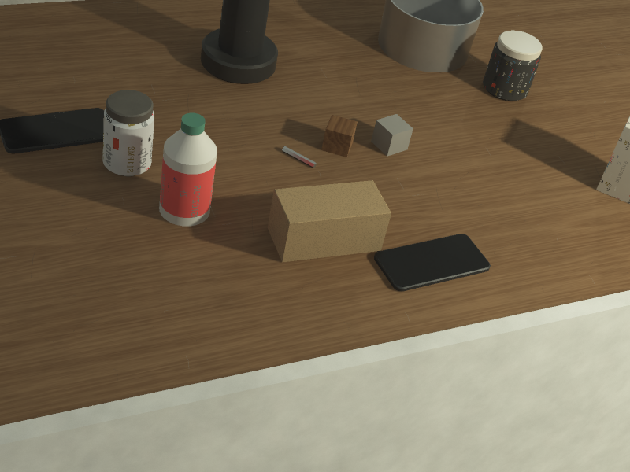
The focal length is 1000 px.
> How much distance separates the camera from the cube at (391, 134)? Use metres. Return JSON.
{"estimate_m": 1.51}
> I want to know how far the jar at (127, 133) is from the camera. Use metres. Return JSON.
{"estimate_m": 1.35}
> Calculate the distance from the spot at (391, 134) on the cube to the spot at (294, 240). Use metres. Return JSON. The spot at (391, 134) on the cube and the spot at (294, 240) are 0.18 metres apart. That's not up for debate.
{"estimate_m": 0.18}
